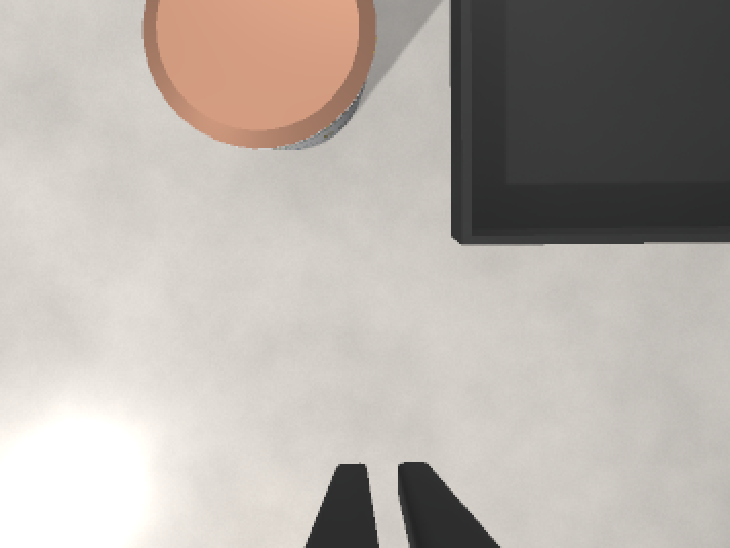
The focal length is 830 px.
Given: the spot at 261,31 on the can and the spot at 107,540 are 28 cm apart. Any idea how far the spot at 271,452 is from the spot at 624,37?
24.6 cm
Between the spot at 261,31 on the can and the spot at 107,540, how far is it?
28 cm
